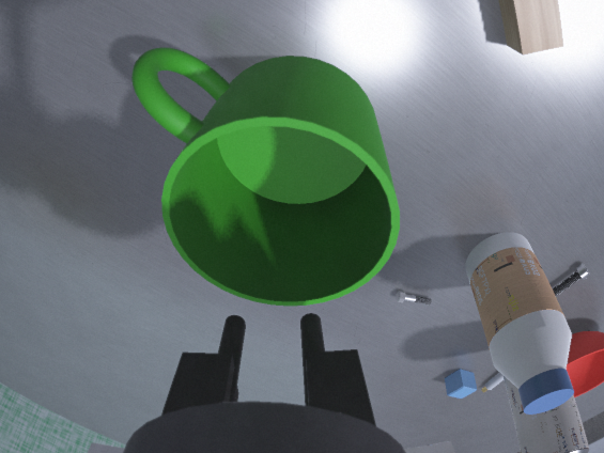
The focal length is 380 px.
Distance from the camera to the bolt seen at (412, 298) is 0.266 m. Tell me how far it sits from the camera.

0.266 m

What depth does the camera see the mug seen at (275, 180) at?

0.21 m

